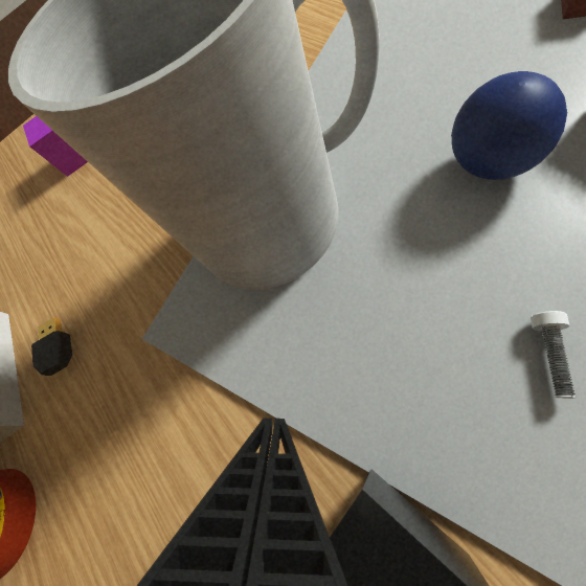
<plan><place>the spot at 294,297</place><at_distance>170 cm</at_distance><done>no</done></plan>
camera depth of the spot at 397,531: 8 cm.
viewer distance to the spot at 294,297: 17 cm.
